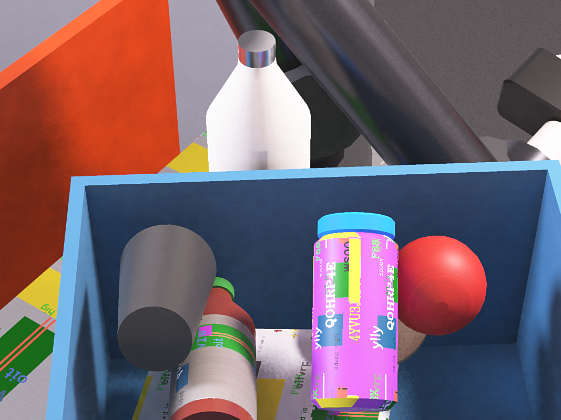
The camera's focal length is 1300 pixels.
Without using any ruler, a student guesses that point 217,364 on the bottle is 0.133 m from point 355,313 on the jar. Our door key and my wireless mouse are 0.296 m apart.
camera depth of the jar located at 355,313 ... 0.946 m
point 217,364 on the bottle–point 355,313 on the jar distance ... 0.111 m
